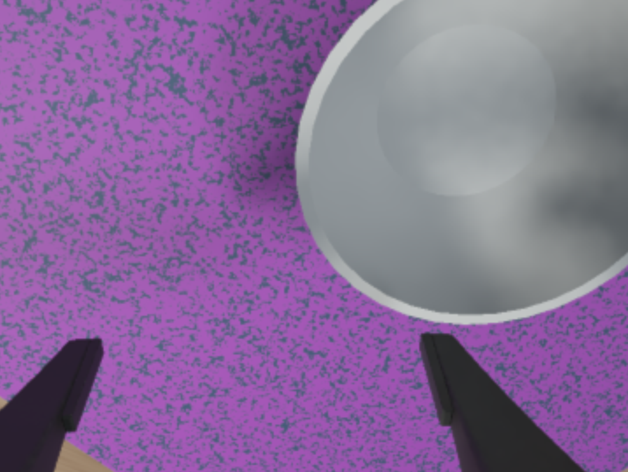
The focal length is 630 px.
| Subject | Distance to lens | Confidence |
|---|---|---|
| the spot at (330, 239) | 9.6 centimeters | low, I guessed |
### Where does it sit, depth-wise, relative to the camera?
About 15.5 centimeters

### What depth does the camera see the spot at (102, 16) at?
About 15.8 centimeters

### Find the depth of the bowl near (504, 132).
About 17.4 centimeters

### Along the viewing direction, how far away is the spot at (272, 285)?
About 20.2 centimeters

